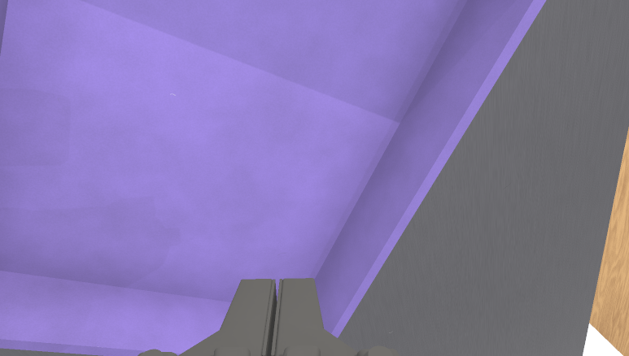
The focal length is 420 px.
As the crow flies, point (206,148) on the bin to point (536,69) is 22.4 cm.
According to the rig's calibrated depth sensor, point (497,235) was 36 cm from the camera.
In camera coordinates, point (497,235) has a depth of 36 cm.
